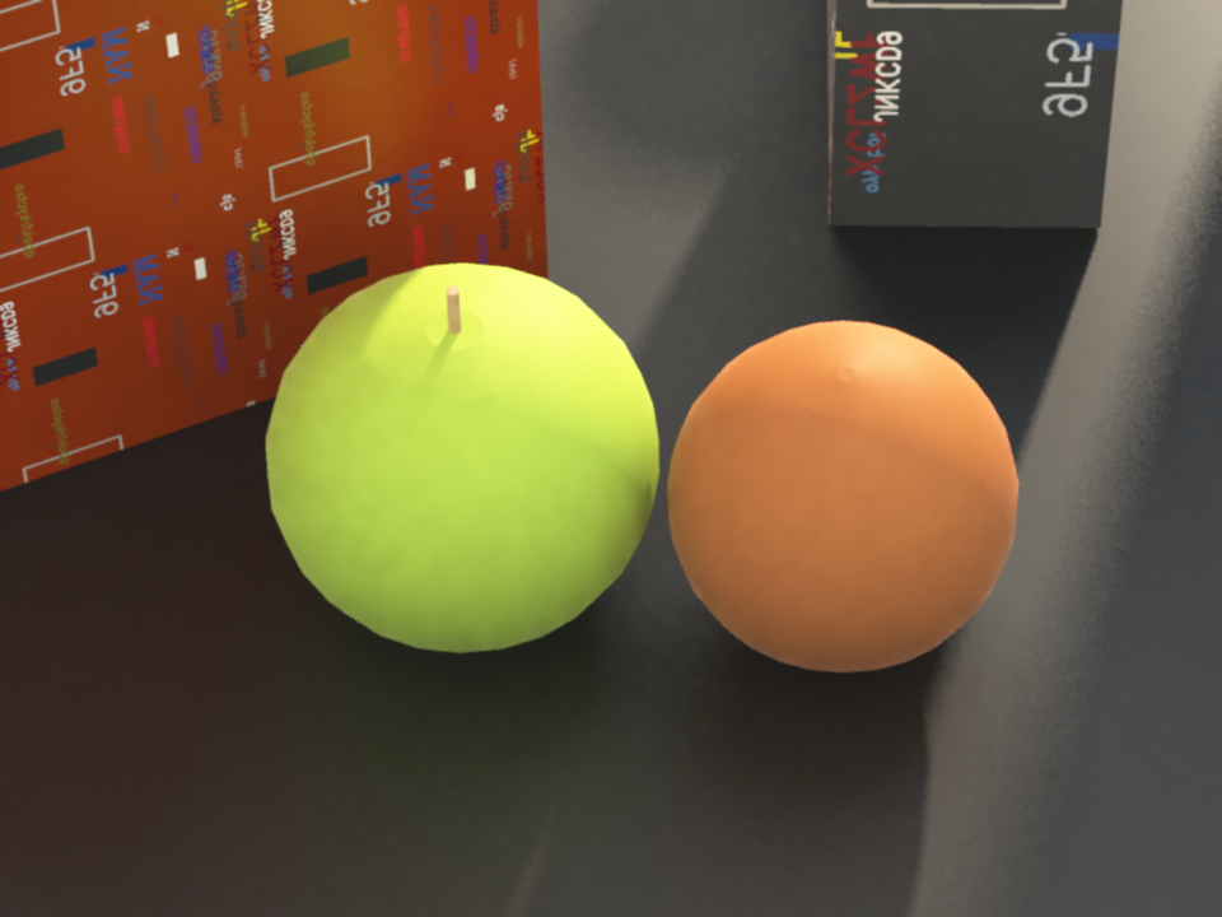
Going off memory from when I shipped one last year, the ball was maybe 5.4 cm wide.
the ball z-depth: 74.5 cm
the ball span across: 6.5 cm
